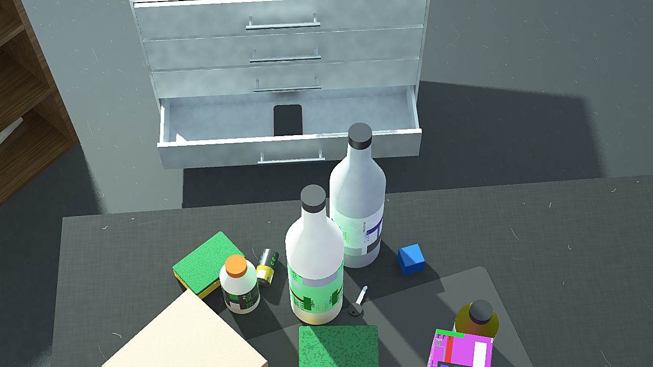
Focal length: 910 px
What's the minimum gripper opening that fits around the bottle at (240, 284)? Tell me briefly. Roughly 0.05 metres.
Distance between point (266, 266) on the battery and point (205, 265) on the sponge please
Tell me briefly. Around 0.09 metres, point to point.
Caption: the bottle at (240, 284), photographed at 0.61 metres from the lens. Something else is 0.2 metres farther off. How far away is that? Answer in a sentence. Going by the figure you gave, it's 0.81 metres.
